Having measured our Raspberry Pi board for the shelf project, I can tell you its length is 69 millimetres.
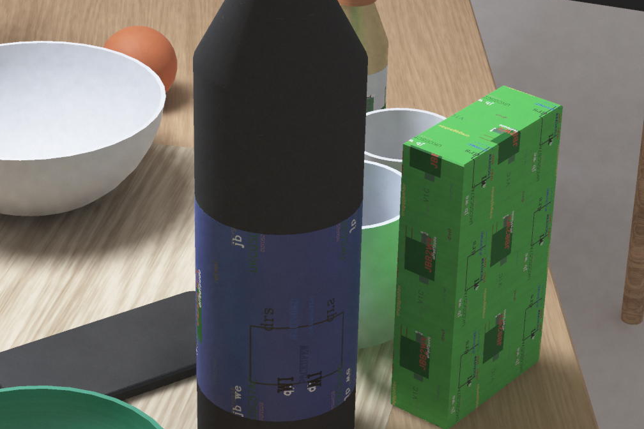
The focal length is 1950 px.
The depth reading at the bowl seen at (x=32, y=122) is 1390 millimetres.
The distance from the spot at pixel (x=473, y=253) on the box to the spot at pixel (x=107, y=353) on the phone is 235 millimetres.
